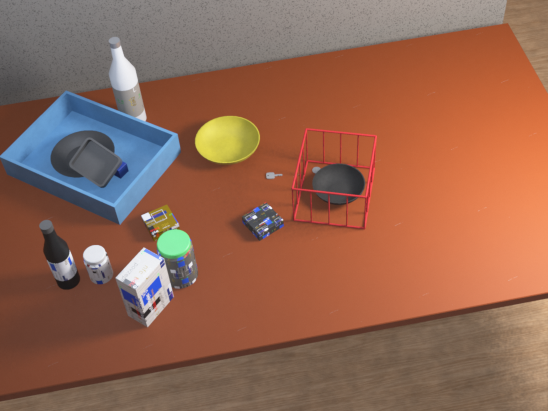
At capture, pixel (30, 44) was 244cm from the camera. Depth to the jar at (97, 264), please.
About 203cm.
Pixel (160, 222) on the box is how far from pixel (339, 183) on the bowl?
About 47cm.
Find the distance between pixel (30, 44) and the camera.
244cm.
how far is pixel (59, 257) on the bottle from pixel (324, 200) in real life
About 66cm.
